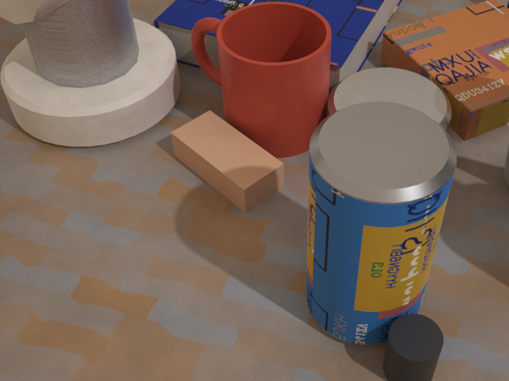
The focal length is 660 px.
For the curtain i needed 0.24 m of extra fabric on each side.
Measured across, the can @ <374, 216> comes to 0.06 m.
